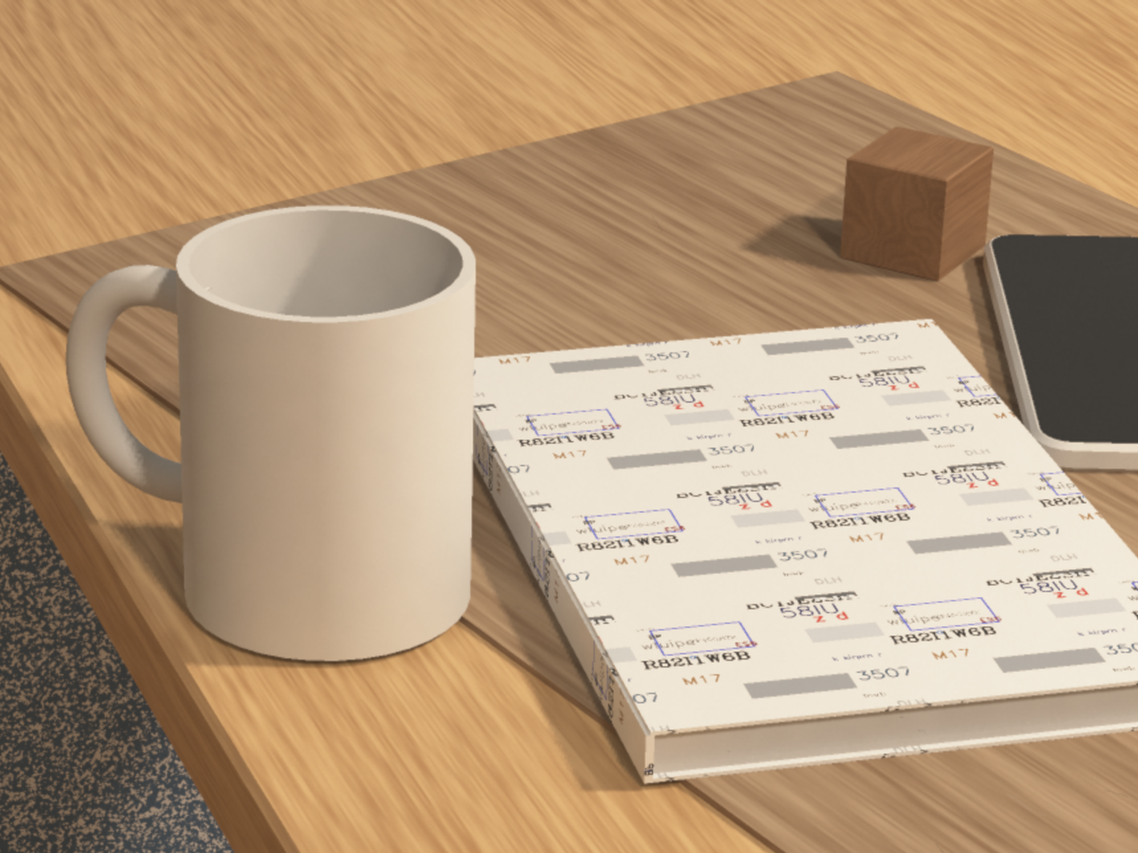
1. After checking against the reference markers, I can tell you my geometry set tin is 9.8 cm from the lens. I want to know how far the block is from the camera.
104.5 cm
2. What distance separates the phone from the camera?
98.7 cm
